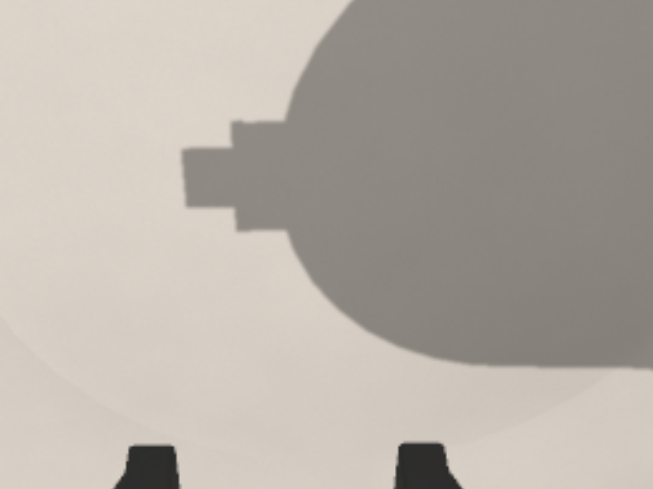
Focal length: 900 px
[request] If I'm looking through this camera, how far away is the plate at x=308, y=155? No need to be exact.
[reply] About 17 cm
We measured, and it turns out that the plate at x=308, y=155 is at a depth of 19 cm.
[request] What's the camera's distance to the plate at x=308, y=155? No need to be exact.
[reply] 19 cm
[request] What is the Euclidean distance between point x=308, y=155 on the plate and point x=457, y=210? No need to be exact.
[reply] About 4 cm
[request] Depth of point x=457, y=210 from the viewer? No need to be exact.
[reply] About 20 cm
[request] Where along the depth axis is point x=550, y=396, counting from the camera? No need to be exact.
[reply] About 24 cm
